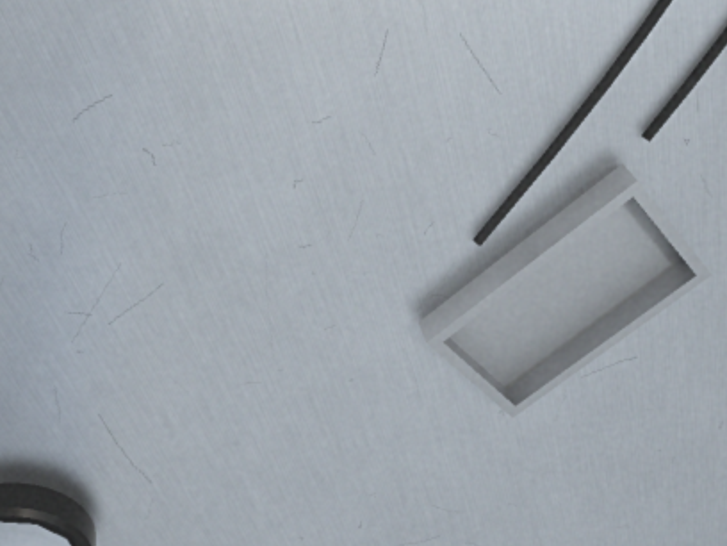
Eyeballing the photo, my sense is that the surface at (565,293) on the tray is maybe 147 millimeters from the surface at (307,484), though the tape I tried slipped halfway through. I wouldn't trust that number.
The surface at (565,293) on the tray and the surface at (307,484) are 181 millimeters apart.
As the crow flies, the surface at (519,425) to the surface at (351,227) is 175 millimeters.
